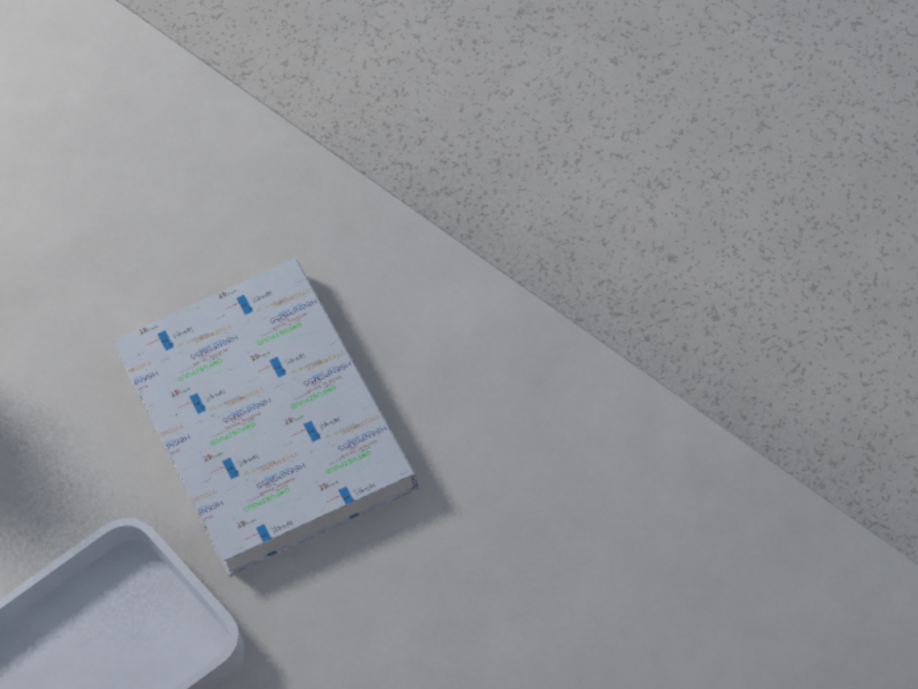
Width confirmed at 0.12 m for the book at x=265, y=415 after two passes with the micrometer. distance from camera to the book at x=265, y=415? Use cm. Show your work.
True size = 12.0 cm (given)
Opposite edges: (172, 460), (357, 369)
Size in the image = sqrt((357 - 172)^2 + (460 - 369)^2) = 206 px
Focal length ≈ 3340 px
Depth = focal length * true size / size in the image = 3340 * 12.0 / 206 = 194.6 cm
